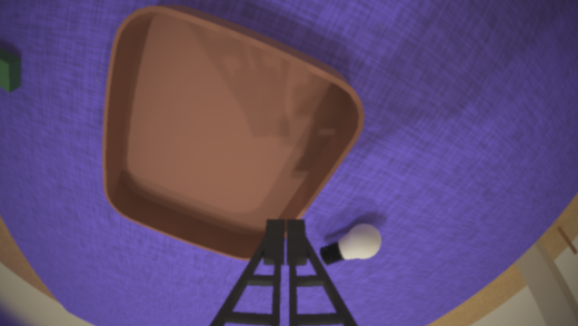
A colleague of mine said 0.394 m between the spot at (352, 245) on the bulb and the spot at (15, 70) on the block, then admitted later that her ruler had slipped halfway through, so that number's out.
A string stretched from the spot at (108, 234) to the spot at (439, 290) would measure 0.429 m.
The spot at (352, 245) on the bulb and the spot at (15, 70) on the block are 0.293 m apart.
